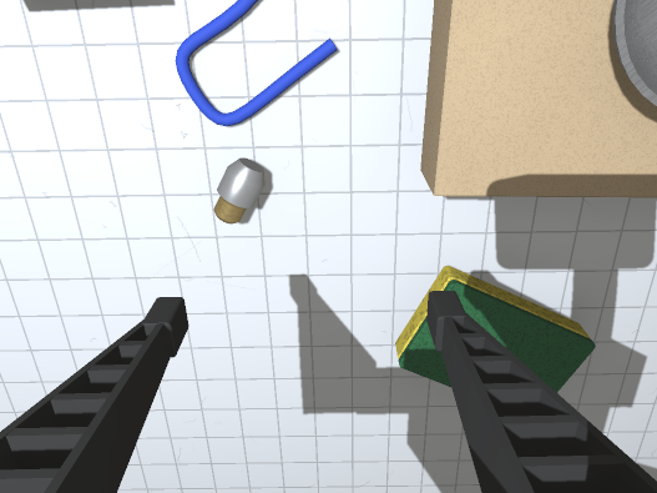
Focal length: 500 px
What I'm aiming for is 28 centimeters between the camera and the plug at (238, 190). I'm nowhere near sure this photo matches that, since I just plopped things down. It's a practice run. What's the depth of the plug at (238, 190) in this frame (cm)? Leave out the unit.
26.1
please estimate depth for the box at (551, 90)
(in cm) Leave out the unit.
21.5
